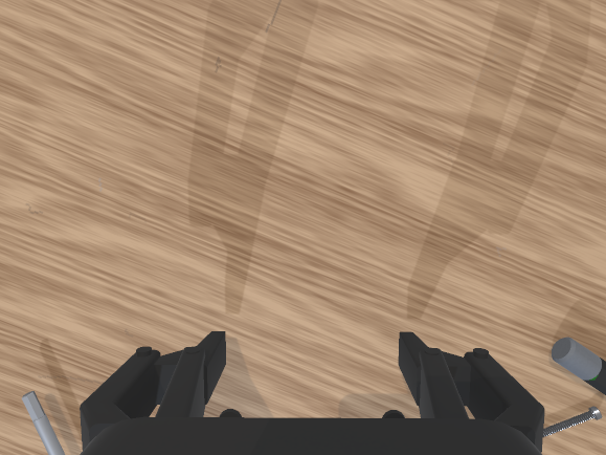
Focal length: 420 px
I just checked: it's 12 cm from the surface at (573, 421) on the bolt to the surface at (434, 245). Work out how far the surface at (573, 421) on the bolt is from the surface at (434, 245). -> 12 cm
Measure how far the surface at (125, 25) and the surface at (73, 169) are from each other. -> I get 7.5 cm.
